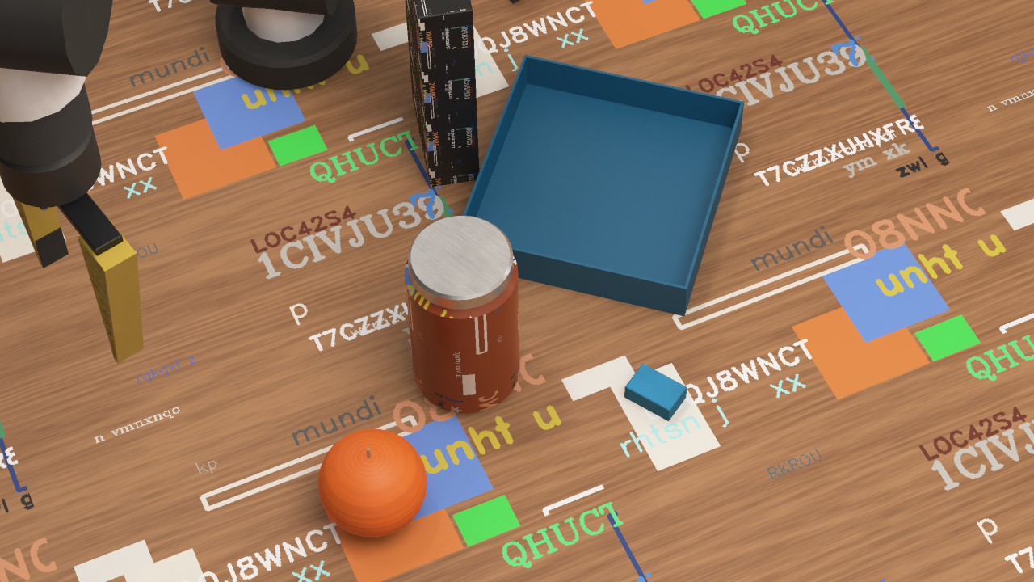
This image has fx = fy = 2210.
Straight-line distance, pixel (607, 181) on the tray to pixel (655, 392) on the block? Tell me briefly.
Around 0.21 meters, point to point.
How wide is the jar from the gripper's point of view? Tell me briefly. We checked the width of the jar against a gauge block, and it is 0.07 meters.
0.07 meters, going by the figure you gave.
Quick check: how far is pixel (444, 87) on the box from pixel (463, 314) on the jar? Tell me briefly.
0.2 meters
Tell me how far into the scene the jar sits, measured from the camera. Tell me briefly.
1.38 meters from the camera.
